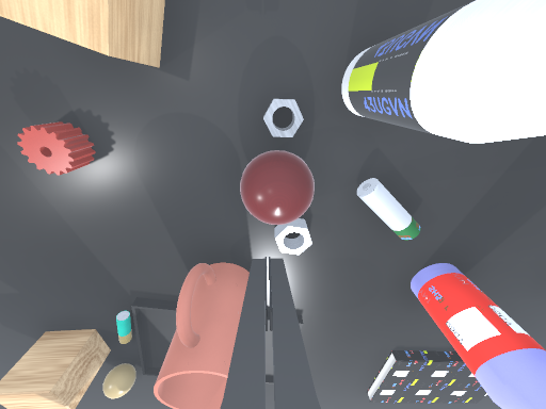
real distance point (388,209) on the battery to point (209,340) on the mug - 180 mm
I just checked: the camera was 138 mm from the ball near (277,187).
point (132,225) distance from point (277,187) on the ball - 168 mm
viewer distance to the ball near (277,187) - 138 mm
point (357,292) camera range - 269 mm
